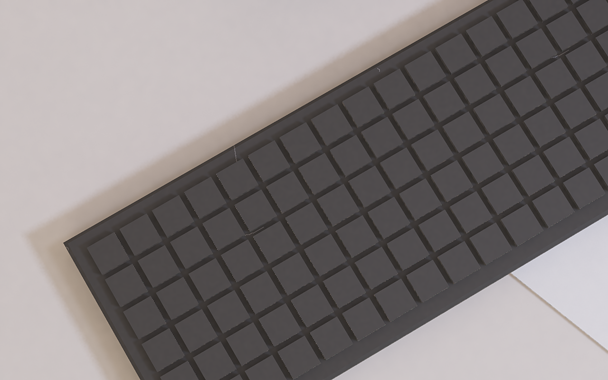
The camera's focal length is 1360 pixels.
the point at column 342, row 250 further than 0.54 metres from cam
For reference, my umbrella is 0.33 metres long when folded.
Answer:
Yes.
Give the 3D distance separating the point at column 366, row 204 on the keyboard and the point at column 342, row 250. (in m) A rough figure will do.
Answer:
0.03
